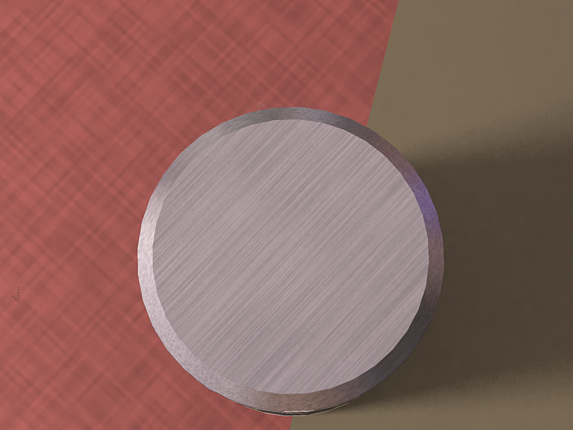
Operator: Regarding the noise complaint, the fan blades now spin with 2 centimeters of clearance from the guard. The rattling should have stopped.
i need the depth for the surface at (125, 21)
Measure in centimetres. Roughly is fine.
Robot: About 45 centimeters
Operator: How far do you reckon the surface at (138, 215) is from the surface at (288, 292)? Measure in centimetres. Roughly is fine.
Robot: About 13 centimeters
